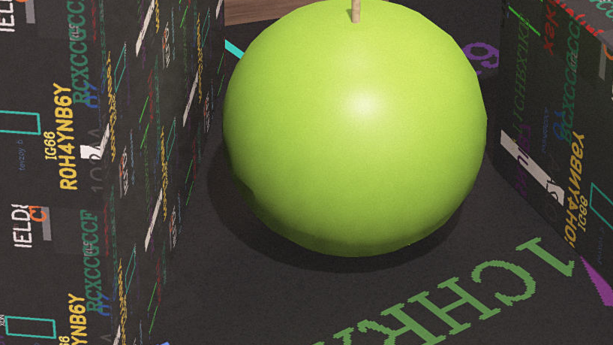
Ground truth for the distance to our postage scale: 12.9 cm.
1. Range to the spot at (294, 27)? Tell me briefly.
The camera is separated from the spot at (294, 27) by 64.5 cm.
